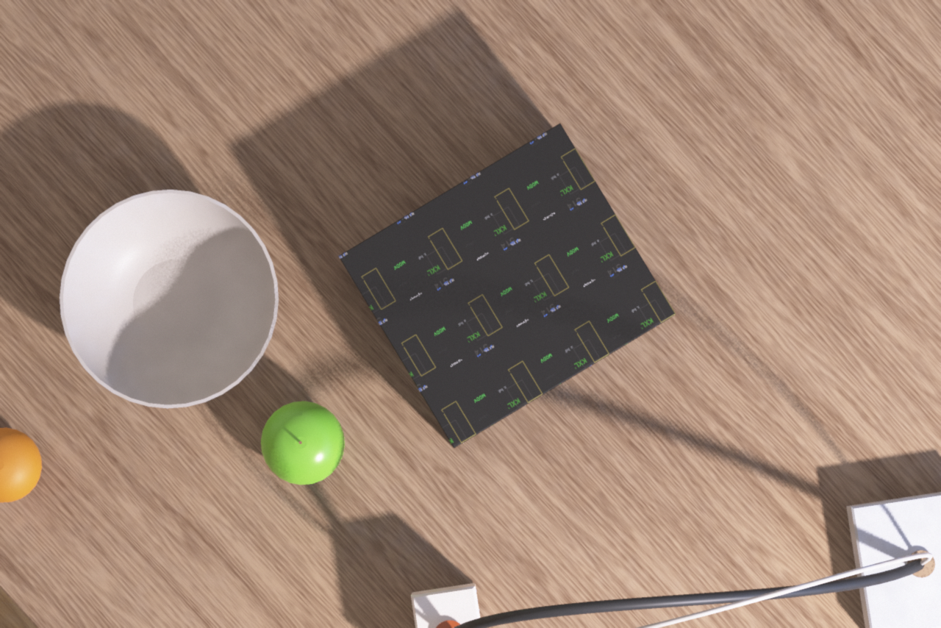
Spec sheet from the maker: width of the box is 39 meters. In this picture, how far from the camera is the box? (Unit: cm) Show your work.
39 meters can't be right, so I'll go by the picture.
True size ≈ 22.6 cm
Edges: (396, 351), (618, 219)
Size in pixels = √((618 − 396)² + (351 − 219)²) = 258 px
Focal length ≈ 3100 px
Distance = focal length × true size / size in pixels = 3100 × 22.6 / 258 = 271.6 cm
